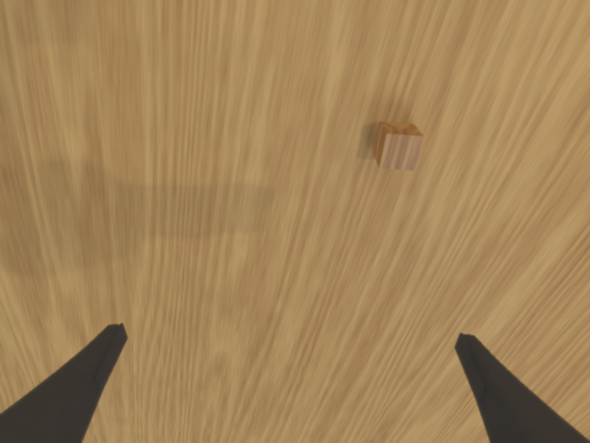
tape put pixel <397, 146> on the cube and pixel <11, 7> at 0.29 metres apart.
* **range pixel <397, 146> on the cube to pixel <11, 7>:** 0.29 metres
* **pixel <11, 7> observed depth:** 0.26 metres
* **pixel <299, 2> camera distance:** 0.26 metres
